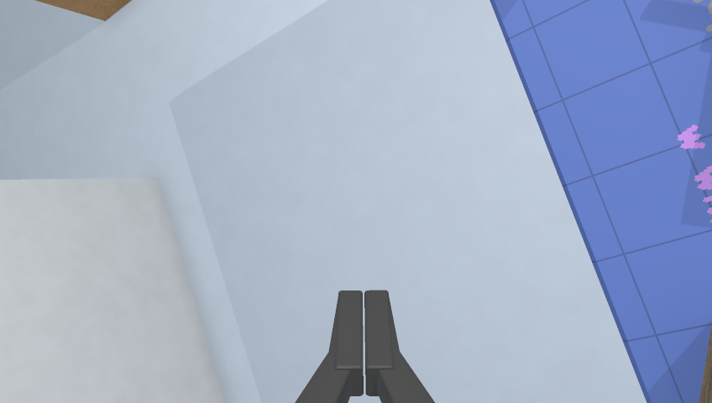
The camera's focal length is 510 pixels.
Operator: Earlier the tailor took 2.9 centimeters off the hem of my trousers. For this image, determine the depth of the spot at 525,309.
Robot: 89 centimeters
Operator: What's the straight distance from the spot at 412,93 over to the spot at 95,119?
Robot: 90 centimeters
